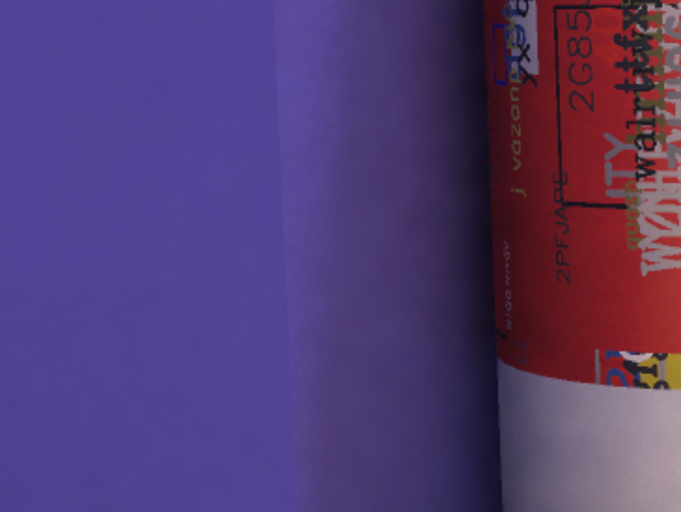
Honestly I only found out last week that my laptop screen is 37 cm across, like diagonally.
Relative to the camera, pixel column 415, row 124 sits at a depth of 43.6 cm.
